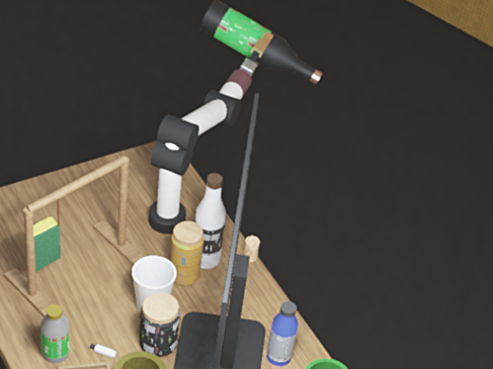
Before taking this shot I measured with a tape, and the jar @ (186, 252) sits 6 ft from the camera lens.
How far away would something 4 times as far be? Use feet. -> That would be 24 ft.
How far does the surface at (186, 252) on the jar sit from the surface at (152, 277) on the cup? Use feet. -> 0.2 ft
